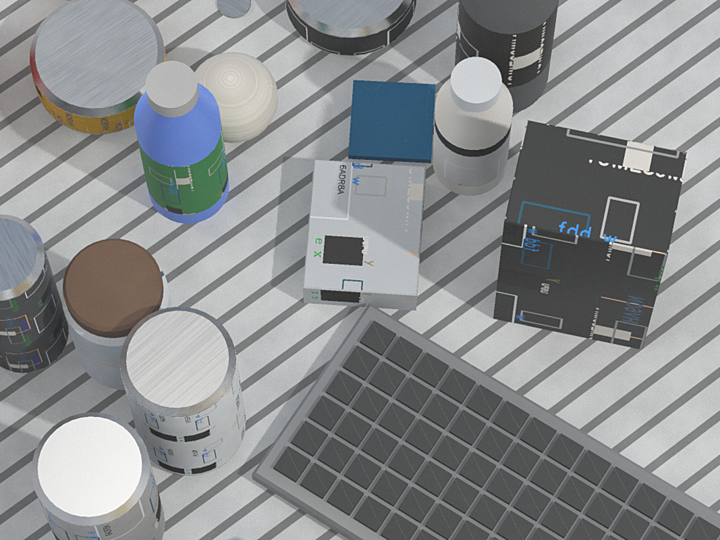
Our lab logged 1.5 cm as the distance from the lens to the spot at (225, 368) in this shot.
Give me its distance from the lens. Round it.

I think there's been a mix-up: it looks like 1.5 meters, not 1.5 cm.

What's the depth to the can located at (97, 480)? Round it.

~1.5 meters

